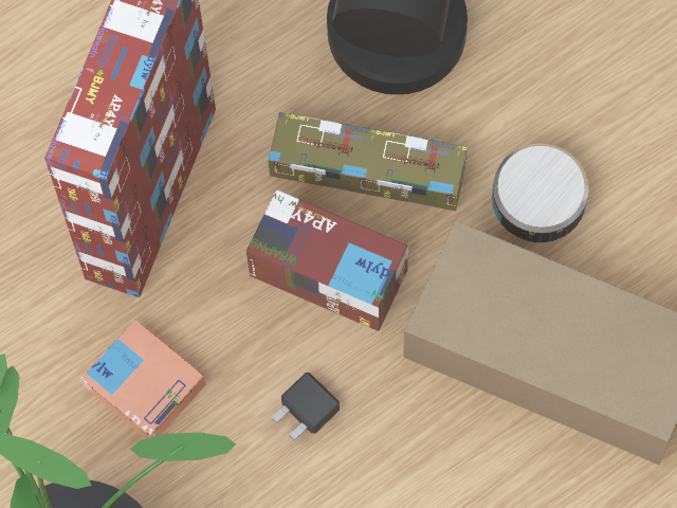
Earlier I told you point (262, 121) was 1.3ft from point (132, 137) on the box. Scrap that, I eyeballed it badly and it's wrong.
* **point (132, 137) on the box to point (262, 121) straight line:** 1ft
